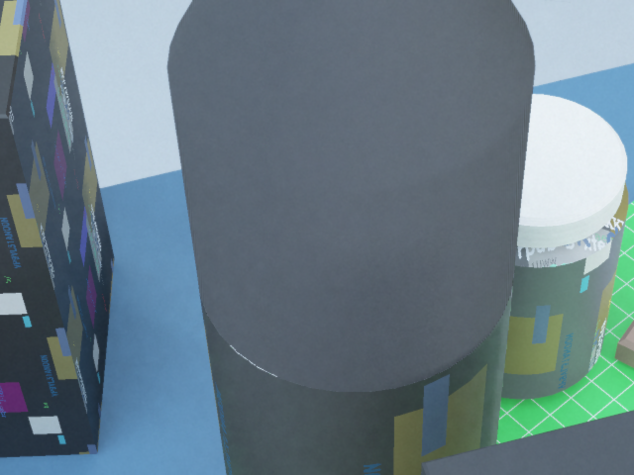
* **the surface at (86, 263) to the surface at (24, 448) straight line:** 3 inches.
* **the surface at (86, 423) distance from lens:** 22 inches.
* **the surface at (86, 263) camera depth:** 22 inches.
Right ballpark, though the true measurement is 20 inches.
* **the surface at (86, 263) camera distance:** 20 inches.
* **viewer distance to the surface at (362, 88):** 12 inches.
